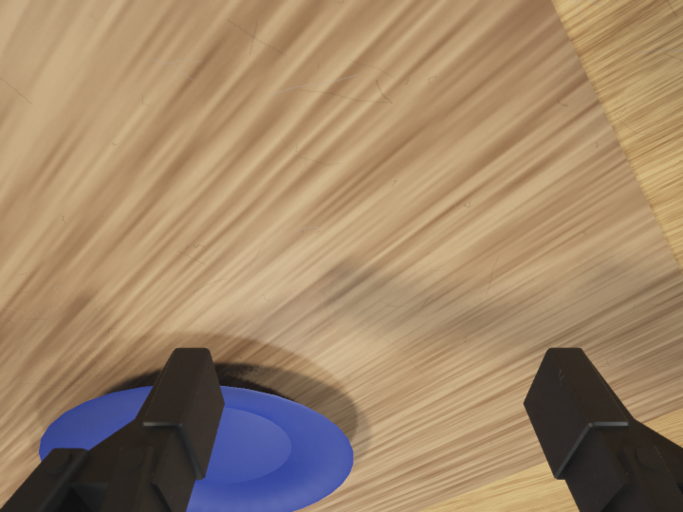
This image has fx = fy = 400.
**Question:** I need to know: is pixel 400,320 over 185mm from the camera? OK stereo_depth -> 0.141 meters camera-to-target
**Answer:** no

